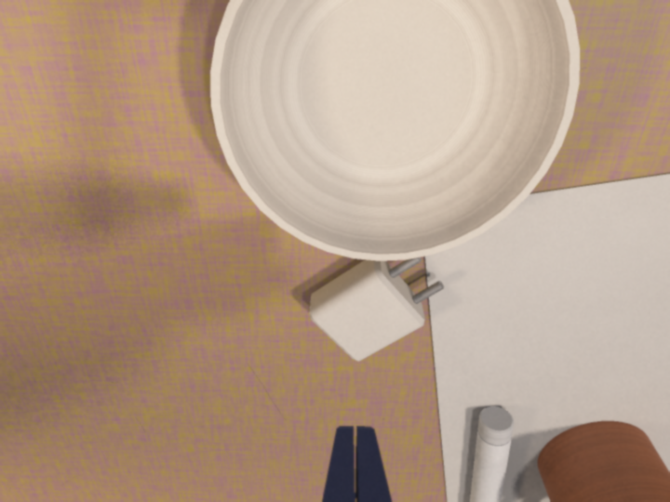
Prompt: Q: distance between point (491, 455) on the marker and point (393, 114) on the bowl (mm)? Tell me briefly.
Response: Around 202 millimeters.

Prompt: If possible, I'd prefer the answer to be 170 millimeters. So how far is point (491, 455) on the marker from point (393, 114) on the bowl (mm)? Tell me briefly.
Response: Straight line: 202 millimeters.

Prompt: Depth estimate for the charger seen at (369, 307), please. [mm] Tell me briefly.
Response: I'd say 225 millimeters.

